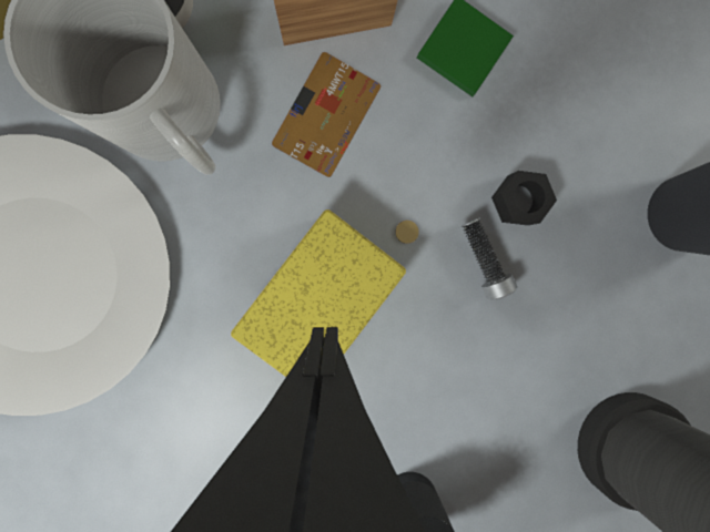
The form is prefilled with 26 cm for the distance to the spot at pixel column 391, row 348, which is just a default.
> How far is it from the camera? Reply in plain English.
The distance from the camera to the spot at pixel column 391, row 348 is 33.1 cm.
